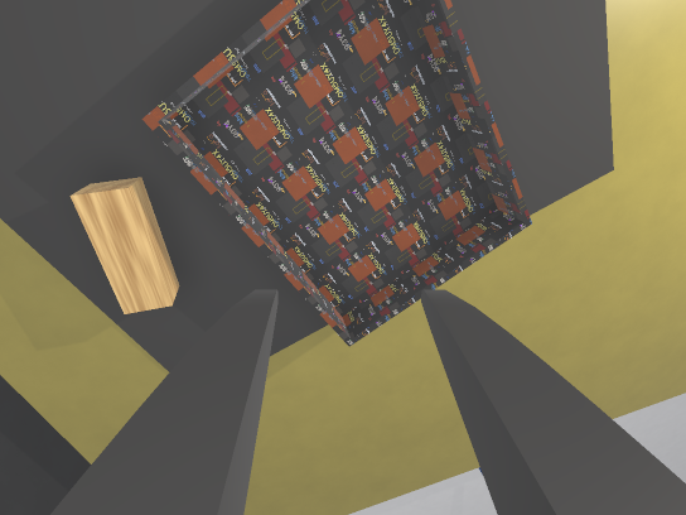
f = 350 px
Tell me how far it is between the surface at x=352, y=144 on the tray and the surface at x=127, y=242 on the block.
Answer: Approximately 22 centimeters.
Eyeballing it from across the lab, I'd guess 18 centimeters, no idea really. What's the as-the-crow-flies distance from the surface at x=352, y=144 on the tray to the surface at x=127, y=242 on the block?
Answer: ~22 centimeters
